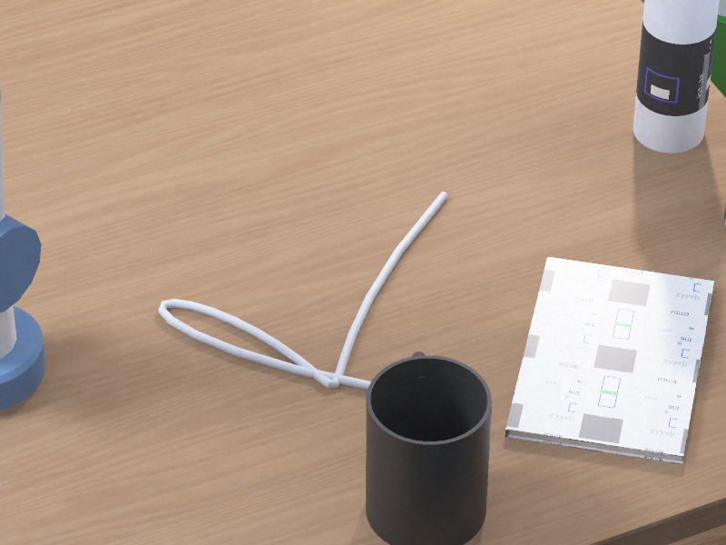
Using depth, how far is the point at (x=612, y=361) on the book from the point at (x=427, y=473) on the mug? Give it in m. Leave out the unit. 0.25
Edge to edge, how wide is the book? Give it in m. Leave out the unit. 0.13
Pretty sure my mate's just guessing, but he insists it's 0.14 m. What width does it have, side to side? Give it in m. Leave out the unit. 0.13
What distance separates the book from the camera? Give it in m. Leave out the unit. 2.14
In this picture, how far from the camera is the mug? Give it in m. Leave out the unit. 1.95
